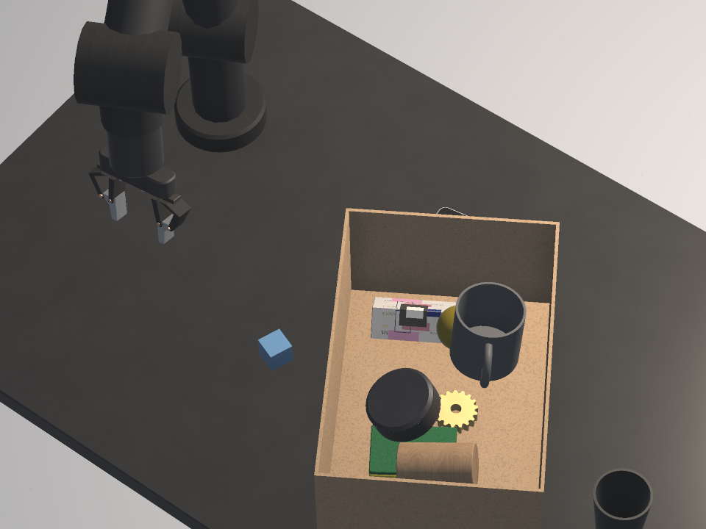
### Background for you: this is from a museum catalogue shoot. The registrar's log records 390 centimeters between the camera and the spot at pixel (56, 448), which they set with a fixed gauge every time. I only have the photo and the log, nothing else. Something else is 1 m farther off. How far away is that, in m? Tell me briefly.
That comes to 4.9 m.

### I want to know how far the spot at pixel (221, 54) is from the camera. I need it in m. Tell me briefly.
The camera sees the spot at pixel (221, 54) at a depth of 3.26 m.

